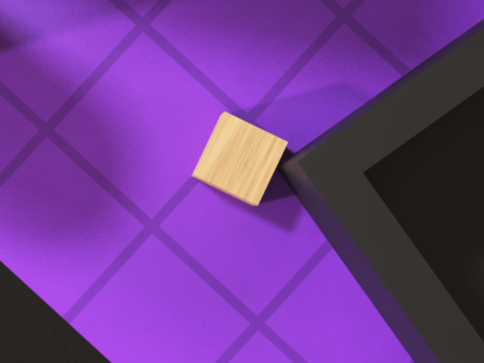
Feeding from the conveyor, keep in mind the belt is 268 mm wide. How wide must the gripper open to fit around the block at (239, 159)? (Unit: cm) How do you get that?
Distance from the camera ≈ 58.5 cm
Opposite edges: (207, 143), (272, 174)
Size in the image = sqrt((272 - 207)^2 + (174 - 143)^2) = 72 px
Focal length ≈ 1830 px
True size = distance from the camera * size in the image / focal length = 58.5 * 72 / 1830 = 2.3 cm
